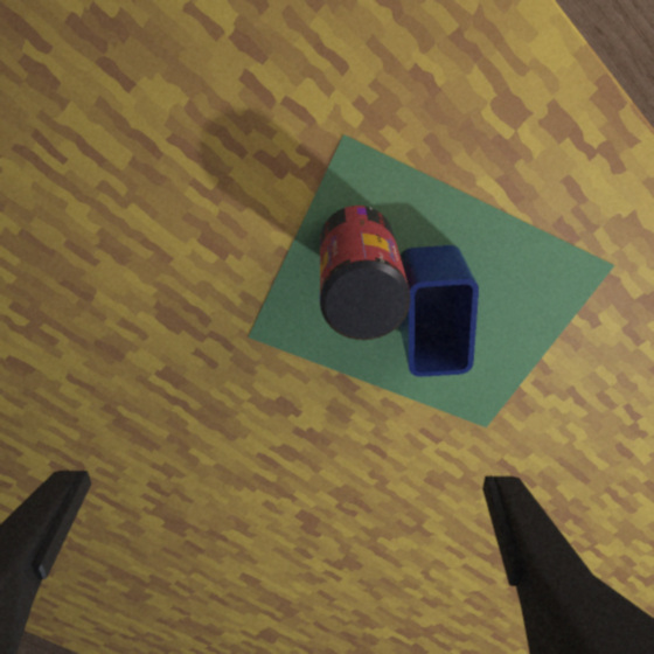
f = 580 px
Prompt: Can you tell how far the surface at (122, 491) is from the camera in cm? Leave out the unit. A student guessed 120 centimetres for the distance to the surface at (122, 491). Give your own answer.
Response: 68.9

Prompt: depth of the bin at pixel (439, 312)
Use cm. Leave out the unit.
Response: 56.2

